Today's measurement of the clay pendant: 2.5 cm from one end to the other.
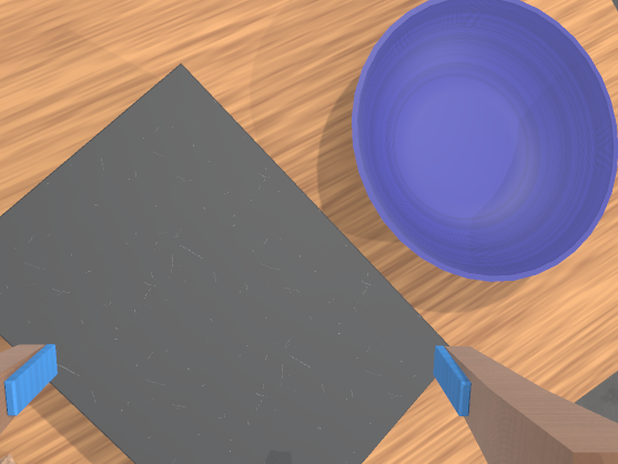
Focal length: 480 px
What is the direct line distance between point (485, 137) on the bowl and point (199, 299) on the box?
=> ~19.5 cm
